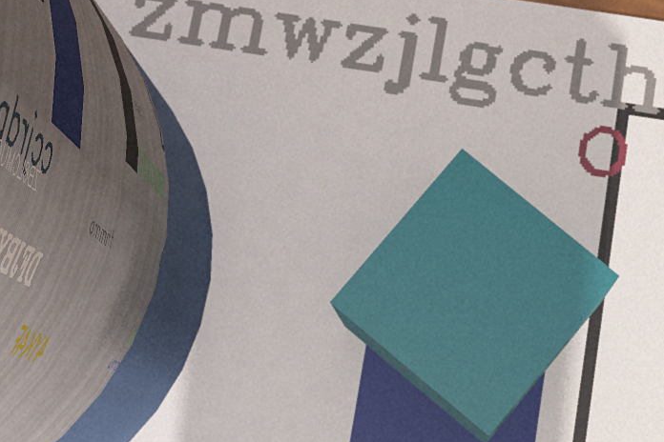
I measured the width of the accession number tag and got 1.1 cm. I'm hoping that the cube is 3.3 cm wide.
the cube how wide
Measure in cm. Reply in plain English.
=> Around 3 cm across.
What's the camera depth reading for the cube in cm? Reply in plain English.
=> About 22 cm.
